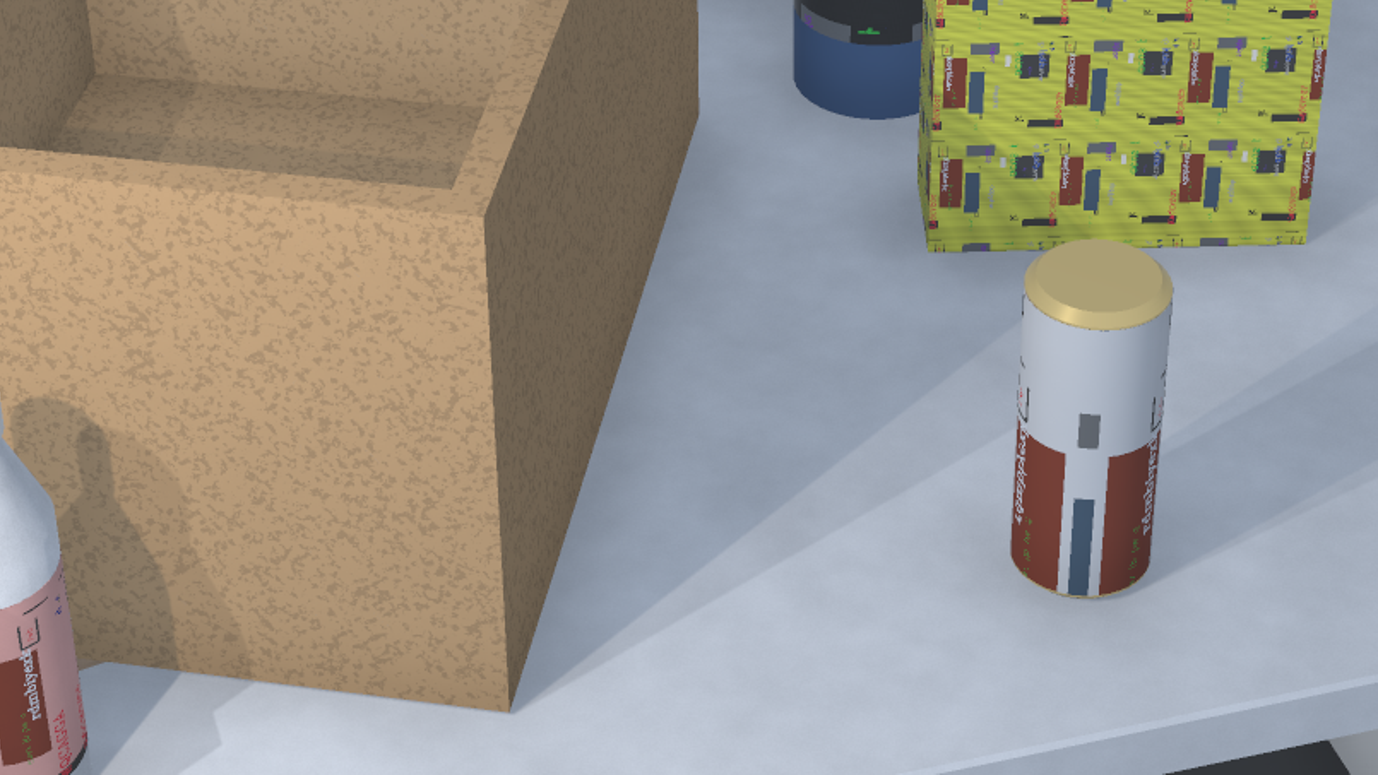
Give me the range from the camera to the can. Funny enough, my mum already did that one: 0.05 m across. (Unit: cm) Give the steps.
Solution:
Actual size: about 5.0 cm (from the question)
Opposite edges: (1018, 415), (1162, 423)
Size in the image = sqrt((1162 - 1018)^2 + (423 - 415)^2) = 144 px
Focal length: about 3410 px
Distance from the camera = focal length * actual size / size in the image = 3410 * 5.0 / 144 = 118.4 cm
